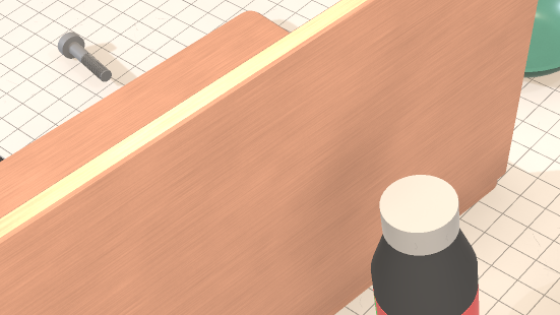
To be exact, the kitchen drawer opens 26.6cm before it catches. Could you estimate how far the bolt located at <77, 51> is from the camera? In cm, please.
roughly 72 centimeters

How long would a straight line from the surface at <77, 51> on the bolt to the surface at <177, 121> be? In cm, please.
roughly 34.9 centimeters

